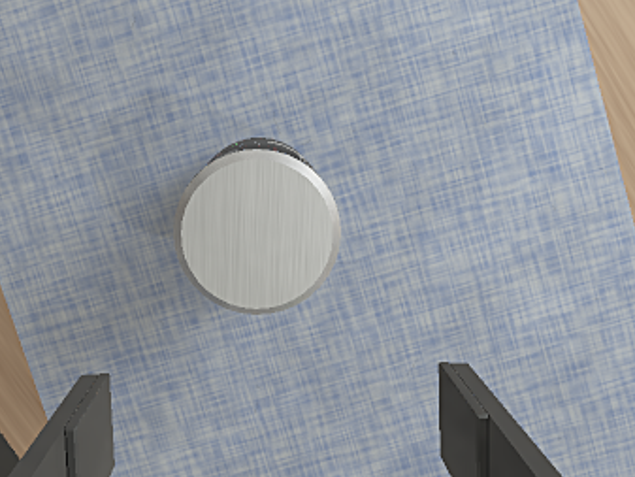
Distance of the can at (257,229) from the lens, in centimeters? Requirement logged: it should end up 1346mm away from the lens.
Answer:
Estimated at 26.6 centimeters.
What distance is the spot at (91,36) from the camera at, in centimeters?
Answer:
Maybe 34.4 centimeters.
